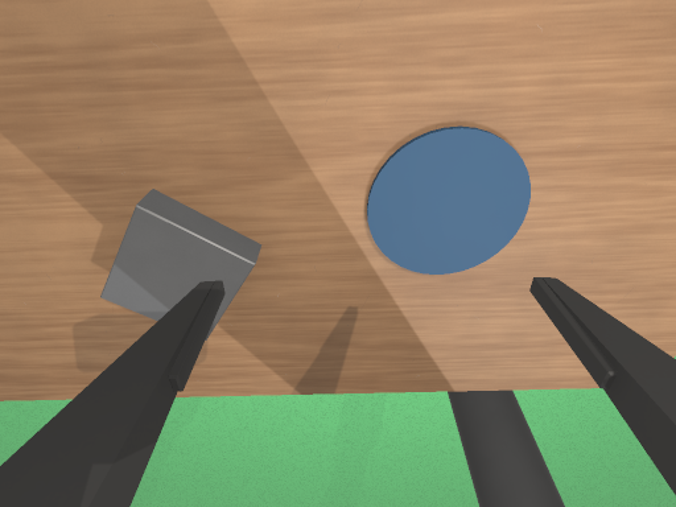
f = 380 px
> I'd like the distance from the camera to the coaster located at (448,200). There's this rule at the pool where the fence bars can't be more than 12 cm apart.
around 21.3 cm
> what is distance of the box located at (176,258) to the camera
around 21.3 cm
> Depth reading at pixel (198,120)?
around 19.4 cm
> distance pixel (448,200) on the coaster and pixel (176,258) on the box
around 15.7 cm
